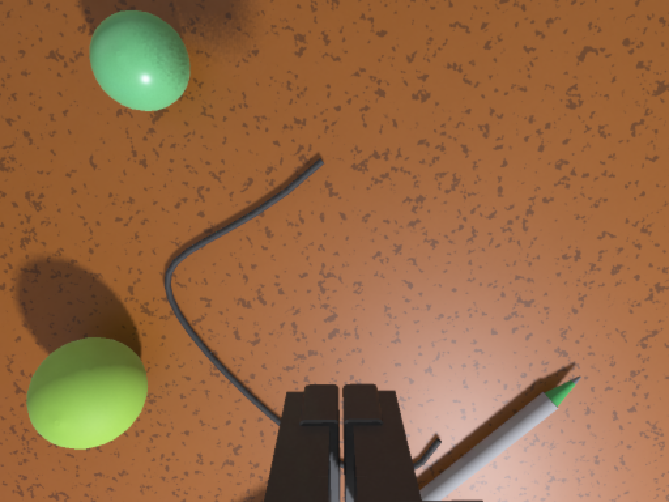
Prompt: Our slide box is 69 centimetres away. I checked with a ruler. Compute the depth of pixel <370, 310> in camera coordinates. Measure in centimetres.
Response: 25.6

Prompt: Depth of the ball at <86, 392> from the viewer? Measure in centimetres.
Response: 21.6

